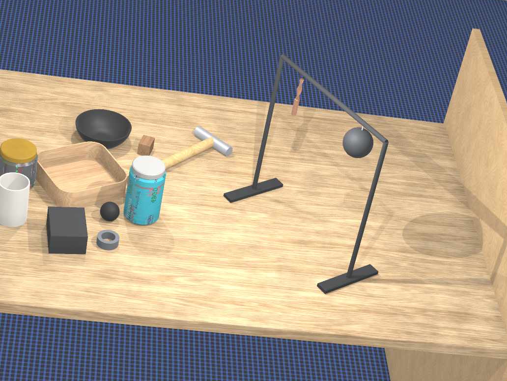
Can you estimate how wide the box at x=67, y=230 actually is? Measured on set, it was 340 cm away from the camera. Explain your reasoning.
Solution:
Distance from the camera: about 340.0 cm (from the question)
Endpoints: (46, 229), (87, 230)
Size in the image = sqrt((87 - 46)^2 + (230 - 229)^2) = 41 px
Focal length: about 1360 px
Actual size = distance from the camera * size in the image / focal length = 340.0 * 41 / 1360 = 10.2 cm
